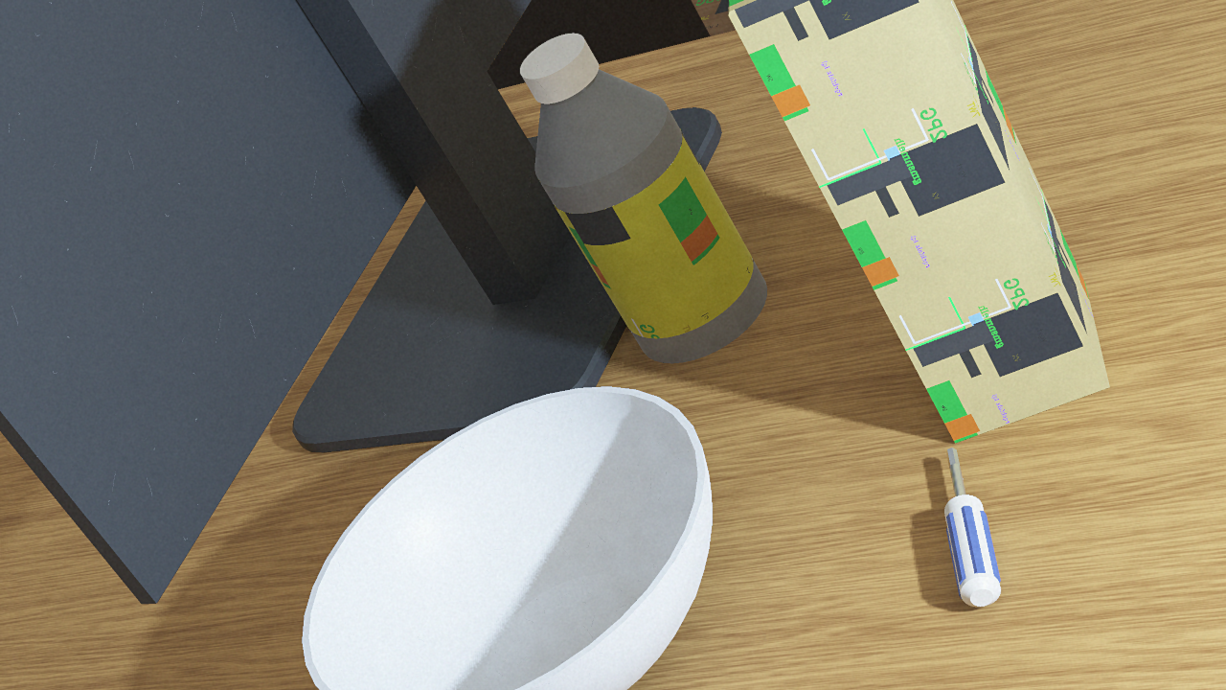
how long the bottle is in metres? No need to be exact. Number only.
0.15

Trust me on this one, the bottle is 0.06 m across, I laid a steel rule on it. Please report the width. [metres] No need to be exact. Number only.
0.06

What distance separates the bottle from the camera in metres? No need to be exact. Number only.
0.99

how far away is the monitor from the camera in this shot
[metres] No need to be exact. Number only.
1

